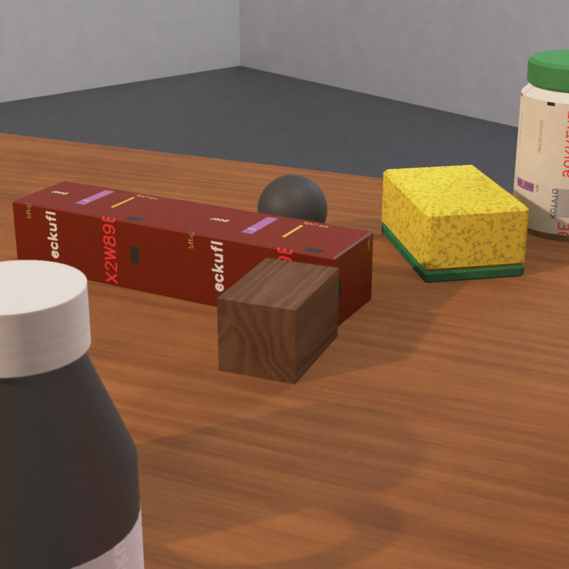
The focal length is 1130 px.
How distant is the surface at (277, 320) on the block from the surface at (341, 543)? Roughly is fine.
12 cm.
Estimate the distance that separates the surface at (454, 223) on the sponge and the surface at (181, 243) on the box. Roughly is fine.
14 cm.
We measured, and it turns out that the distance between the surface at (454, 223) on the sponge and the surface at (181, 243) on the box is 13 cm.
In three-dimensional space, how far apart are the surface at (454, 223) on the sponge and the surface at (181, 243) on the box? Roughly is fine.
13 cm.
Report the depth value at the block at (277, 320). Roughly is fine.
44 cm.
